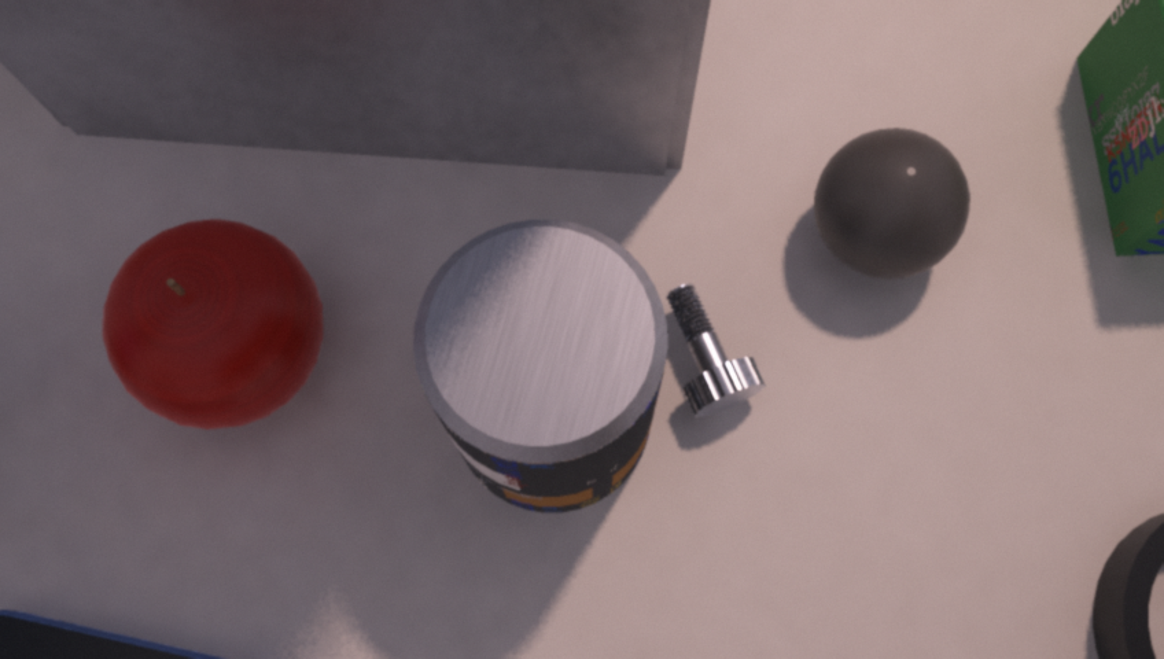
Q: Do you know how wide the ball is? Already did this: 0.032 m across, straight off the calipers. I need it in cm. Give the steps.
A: True span = 3.2 cm (as stated)
There's nothing to calculate: the width is 3.2 cm.
